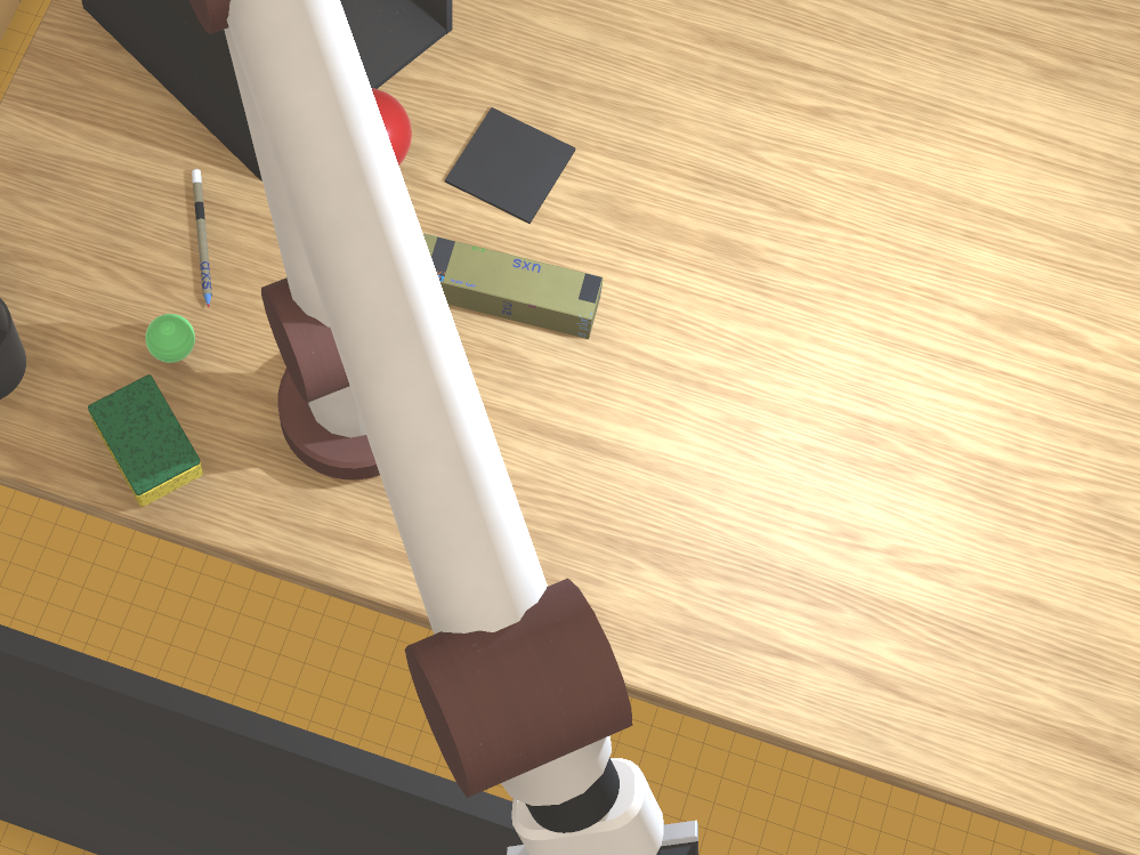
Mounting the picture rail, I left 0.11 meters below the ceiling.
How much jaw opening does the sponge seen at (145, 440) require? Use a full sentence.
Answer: The span of the sponge seen at (145, 440) from edge to edge is 0.06 meters.
